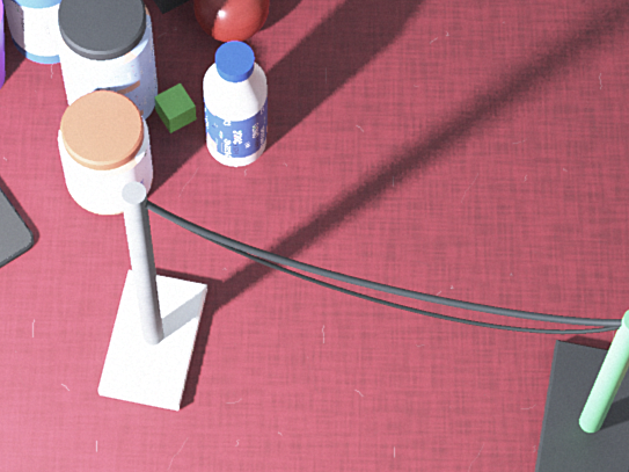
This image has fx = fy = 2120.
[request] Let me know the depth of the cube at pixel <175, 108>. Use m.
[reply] 1.74 m
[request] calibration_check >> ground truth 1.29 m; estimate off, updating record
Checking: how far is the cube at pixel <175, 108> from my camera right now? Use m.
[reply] 1.29 m
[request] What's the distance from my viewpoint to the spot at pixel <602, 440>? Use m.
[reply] 1.22 m
